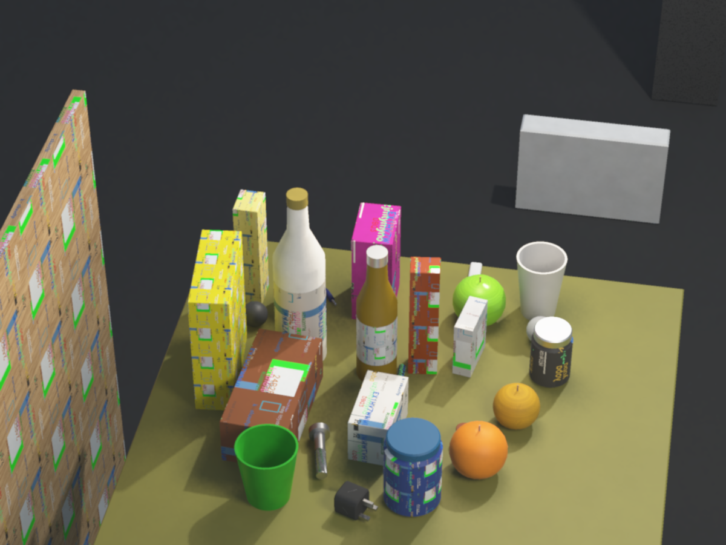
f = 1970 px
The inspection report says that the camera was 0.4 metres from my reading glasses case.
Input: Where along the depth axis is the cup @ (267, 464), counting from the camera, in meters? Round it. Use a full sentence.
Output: The z-distance from the camera to the cup @ (267, 464) is 2.8 metres.
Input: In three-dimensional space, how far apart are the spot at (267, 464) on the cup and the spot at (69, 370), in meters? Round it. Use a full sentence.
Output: In the real scene, the spot at (267, 464) on the cup and the spot at (69, 370) are separated by 0.5 metres, point to point.
